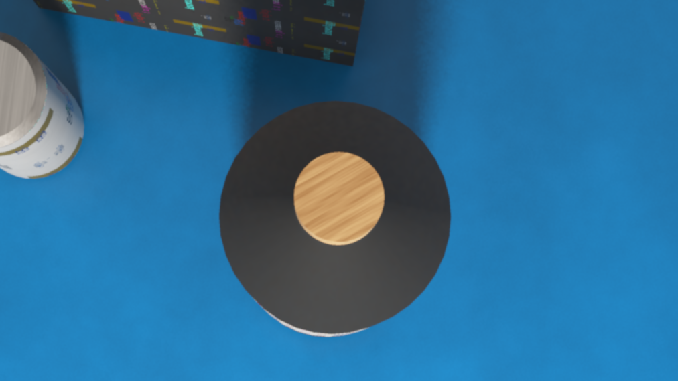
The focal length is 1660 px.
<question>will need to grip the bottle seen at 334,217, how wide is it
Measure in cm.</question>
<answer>8.7 centimetres</answer>
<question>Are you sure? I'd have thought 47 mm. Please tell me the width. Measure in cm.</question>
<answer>8.7 centimetres</answer>
